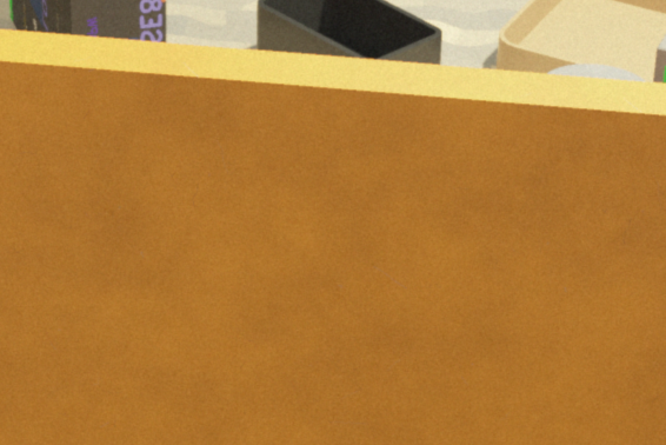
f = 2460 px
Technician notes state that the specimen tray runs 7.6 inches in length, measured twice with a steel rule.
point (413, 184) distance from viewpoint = 30.3 inches
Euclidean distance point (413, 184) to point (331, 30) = 34.4 inches
